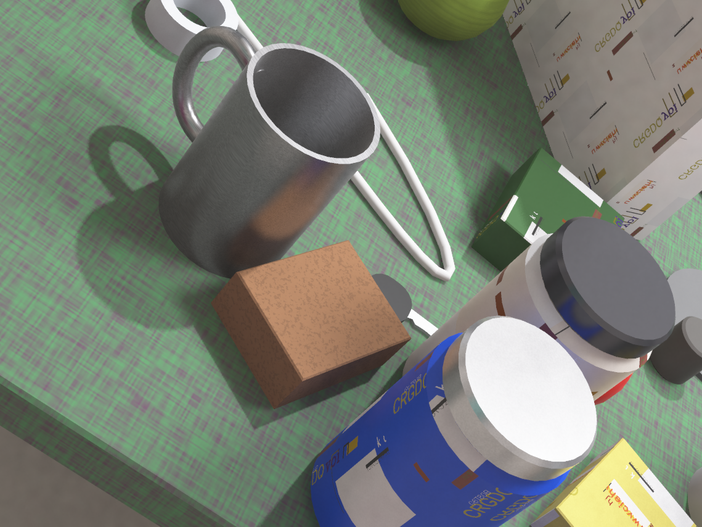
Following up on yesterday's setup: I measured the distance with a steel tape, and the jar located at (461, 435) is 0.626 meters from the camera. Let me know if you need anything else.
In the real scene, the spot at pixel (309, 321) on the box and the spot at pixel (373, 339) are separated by 0.046 meters, point to point.
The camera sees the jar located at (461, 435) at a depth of 0.626 meters.
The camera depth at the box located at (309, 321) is 0.755 meters.
